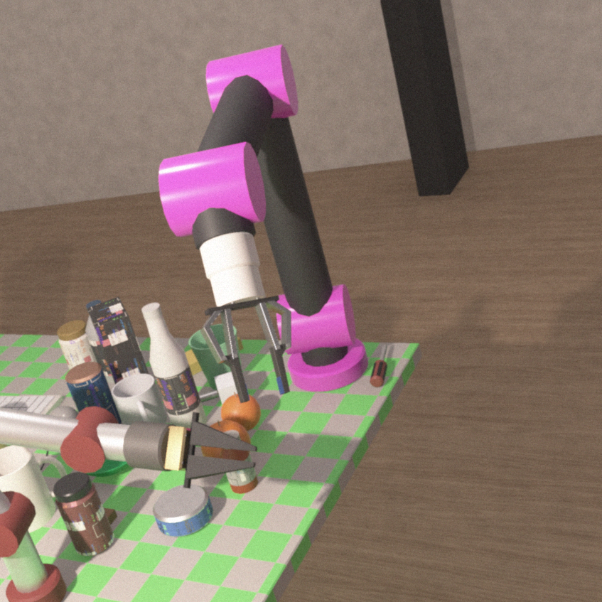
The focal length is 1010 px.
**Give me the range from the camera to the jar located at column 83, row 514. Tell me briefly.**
Roughly 1.44 metres.

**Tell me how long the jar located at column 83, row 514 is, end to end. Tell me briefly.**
Roughly 0.12 metres at its longest.

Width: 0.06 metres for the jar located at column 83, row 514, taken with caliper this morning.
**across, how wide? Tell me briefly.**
0.06 metres, as you mentioned.

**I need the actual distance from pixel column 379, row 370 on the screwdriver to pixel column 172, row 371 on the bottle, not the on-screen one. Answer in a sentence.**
I get 0.35 metres.

